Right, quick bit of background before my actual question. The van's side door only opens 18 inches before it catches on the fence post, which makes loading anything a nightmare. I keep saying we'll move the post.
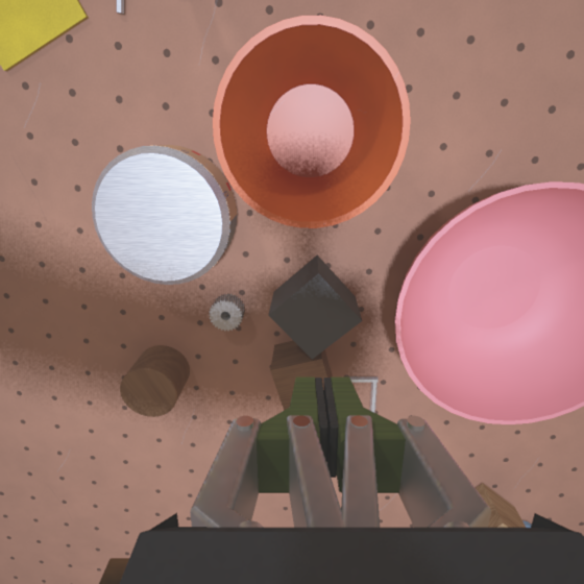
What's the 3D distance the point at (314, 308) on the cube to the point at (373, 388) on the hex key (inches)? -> 4.1 inches
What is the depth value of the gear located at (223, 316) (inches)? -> 11.5 inches
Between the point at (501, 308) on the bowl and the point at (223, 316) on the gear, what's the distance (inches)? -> 7.8 inches
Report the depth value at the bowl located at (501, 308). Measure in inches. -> 11.3 inches
